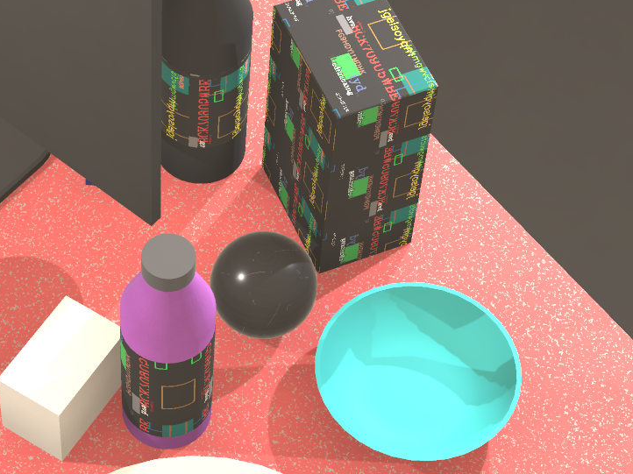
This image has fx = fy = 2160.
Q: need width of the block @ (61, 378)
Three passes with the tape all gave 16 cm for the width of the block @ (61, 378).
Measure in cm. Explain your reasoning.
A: True size ≈ 16.0 cm (as stated)
So the width is 16.0 cm.
